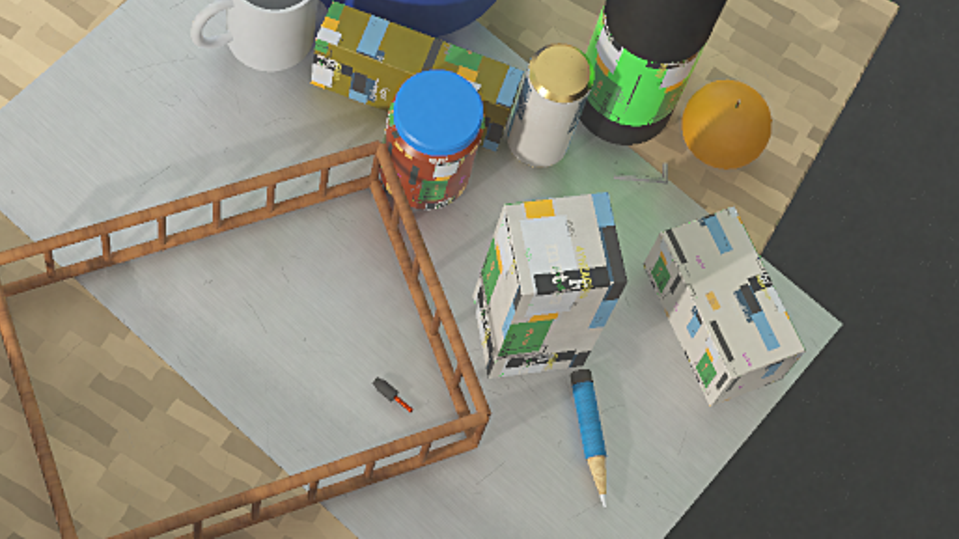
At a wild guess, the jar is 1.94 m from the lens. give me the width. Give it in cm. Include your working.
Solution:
Distance: about 157.9 cm
Opposite edges: (387, 130), (476, 148)
Size in the image = sqrt((476 - 387)^2 + (148 - 130)^2) = 91 px
Focal length: about 2000 px
Real size = distance * size in the image / focal length = 157.9 * 91 / 2000 = 7.2 cm
